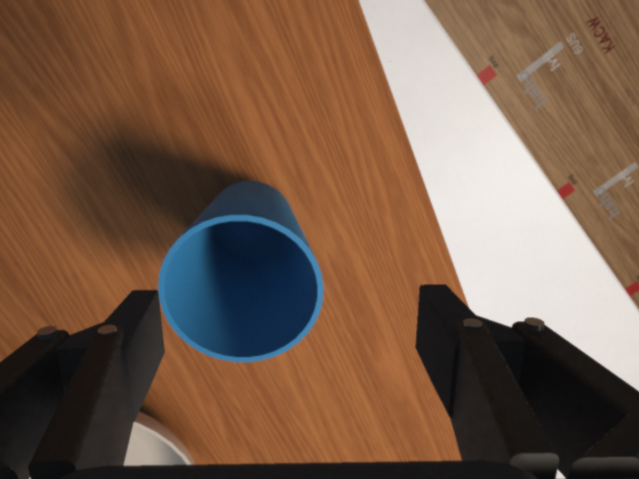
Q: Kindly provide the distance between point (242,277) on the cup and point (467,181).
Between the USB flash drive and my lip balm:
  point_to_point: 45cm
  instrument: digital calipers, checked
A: 16.6cm
